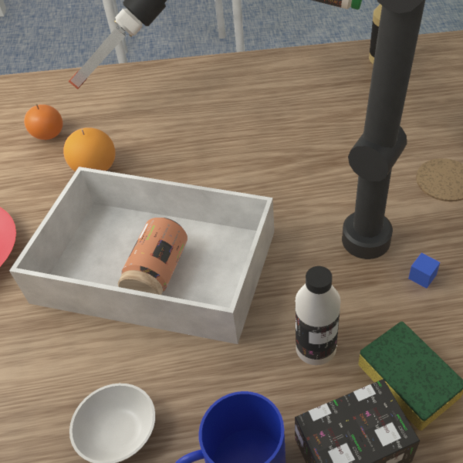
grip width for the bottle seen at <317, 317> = 2 inches
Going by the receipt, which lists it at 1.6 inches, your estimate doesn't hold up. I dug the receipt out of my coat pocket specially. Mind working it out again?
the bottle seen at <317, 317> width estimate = 1.6 inches
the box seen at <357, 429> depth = 20.8 inches
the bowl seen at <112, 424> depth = 22.8 inches
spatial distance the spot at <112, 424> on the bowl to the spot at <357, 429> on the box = 9.3 inches
